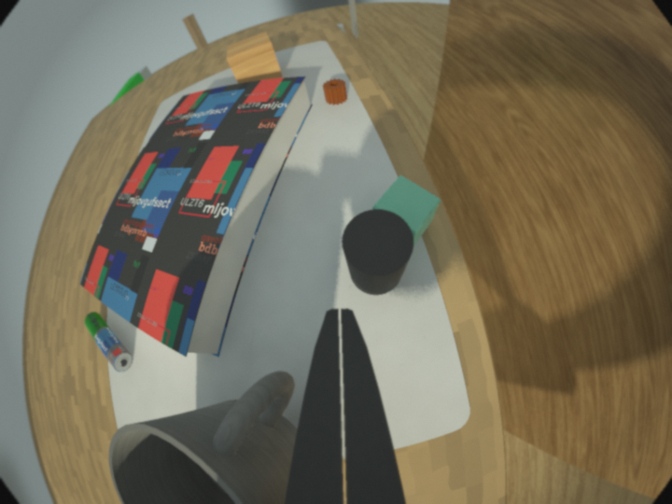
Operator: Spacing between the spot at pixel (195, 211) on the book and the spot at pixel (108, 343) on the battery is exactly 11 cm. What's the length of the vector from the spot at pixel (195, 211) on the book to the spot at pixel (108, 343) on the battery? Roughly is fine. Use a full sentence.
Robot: The straight-line distance between the spot at pixel (195, 211) on the book and the spot at pixel (108, 343) on the battery is 11 cm.
